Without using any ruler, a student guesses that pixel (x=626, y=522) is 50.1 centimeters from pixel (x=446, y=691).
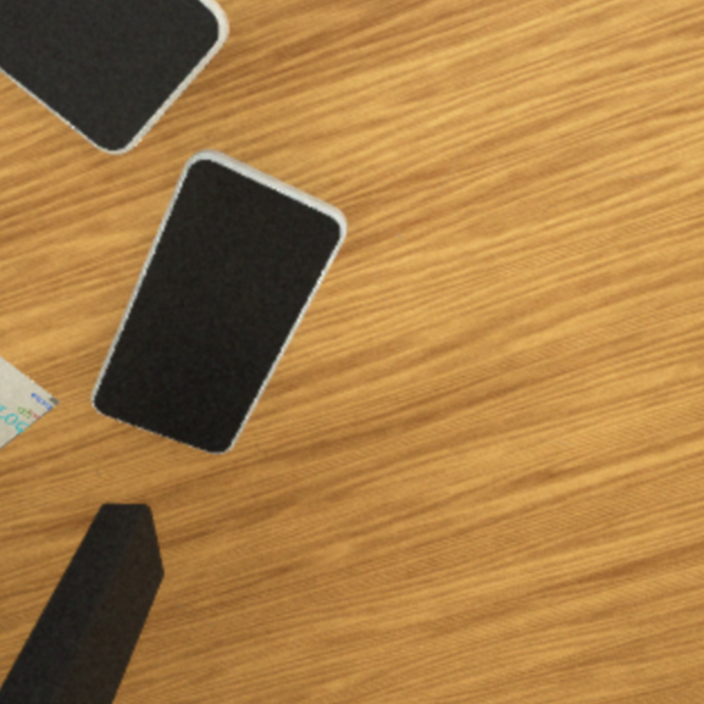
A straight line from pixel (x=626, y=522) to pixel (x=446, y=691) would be 17.3 centimeters long.
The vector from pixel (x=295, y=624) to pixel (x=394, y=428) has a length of 15.5 centimeters.
